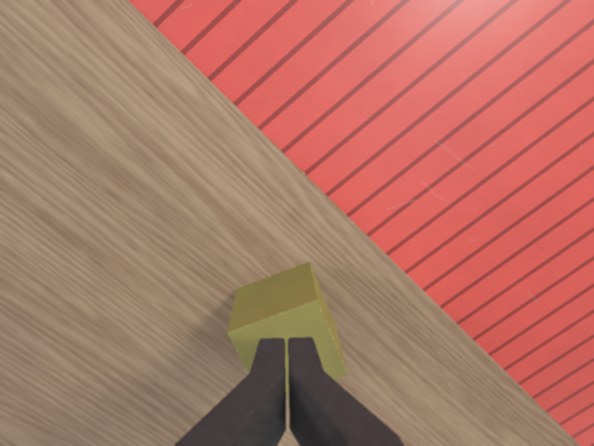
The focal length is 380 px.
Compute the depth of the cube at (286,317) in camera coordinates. 14.5 centimeters.
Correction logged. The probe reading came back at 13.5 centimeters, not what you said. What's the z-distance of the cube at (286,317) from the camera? 13.5 centimeters.
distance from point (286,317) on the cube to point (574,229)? 13.4 centimeters.
